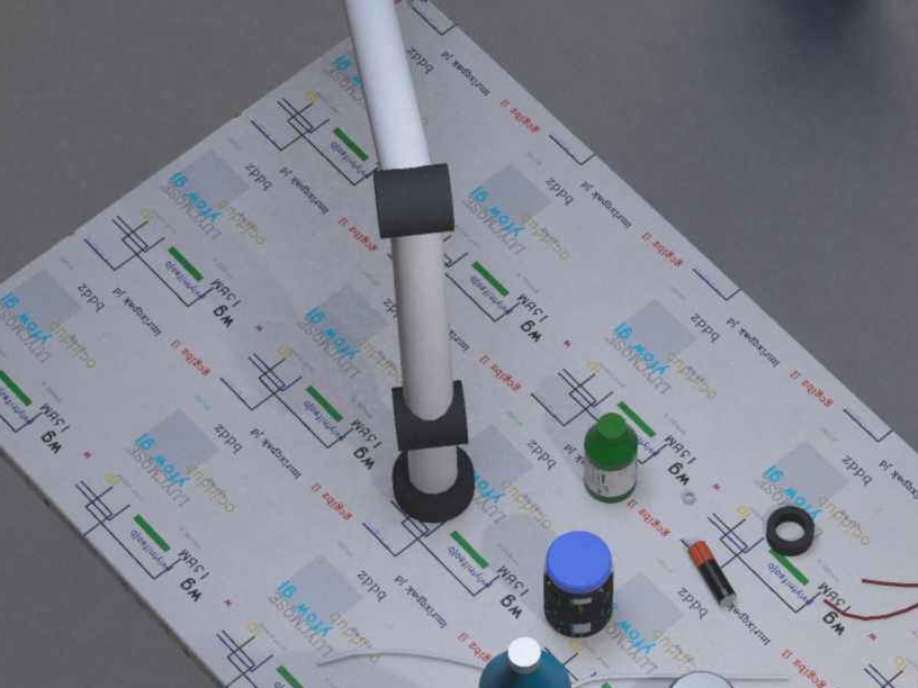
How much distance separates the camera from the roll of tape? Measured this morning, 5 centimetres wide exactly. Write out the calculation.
True size ≈ 5.0 cm (your figure)
Edge pixels: (766, 531), (813, 531)
Apparent size = 813 - 766 = 47 px
Focal length ≈ 3820 px
Depth = focal length × true size / apparent size = 3820 × 5.0 / 47 = 406.4 cm
